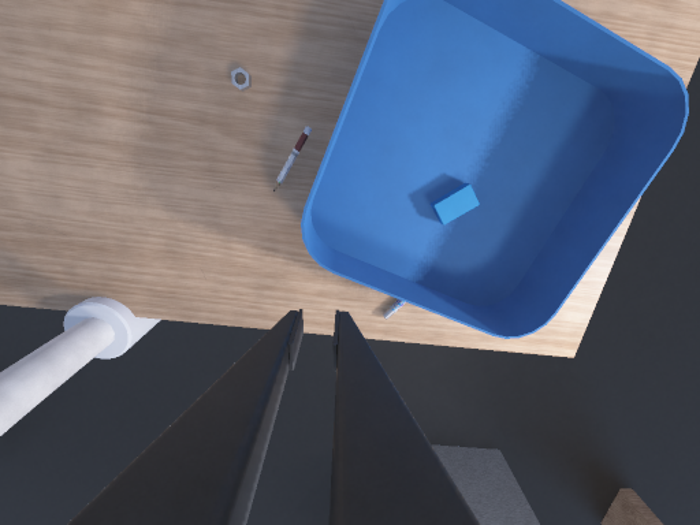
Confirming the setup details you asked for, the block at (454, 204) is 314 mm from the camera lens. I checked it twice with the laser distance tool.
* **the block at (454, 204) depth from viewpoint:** 314 mm
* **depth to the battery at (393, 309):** 360 mm
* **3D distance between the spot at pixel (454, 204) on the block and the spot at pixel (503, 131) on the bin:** 85 mm
